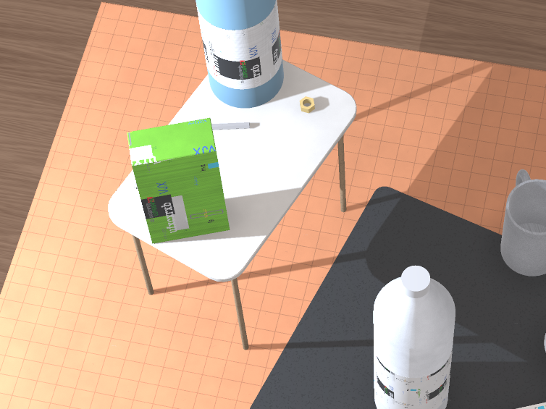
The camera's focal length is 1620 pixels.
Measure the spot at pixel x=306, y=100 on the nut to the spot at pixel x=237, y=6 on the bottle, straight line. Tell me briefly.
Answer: Roughly 0.7ft.
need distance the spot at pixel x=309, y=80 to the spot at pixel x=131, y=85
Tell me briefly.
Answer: Around 1.2ft, point to point.
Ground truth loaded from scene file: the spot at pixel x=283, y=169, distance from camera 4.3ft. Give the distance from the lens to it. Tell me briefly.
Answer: The answer is 4.3ft.
